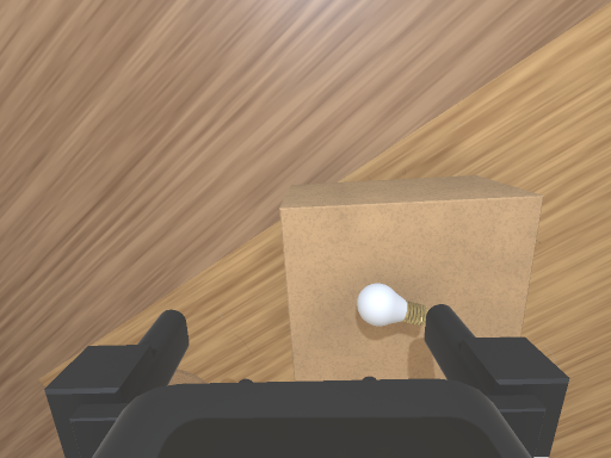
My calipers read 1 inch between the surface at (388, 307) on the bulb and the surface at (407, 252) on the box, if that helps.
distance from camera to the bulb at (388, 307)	5 inches
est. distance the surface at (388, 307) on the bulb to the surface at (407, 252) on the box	1 inch
